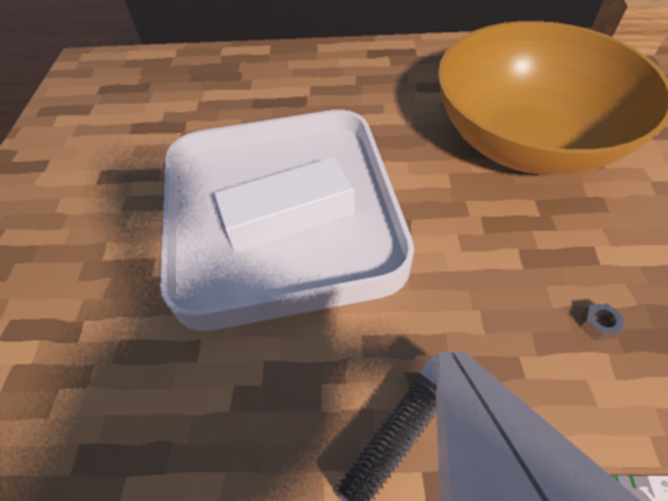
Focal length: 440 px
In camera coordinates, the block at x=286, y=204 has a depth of 24.7 cm.
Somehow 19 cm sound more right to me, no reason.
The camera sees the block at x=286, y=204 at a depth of 24.7 cm.
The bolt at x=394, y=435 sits 17.9 cm from the camera.
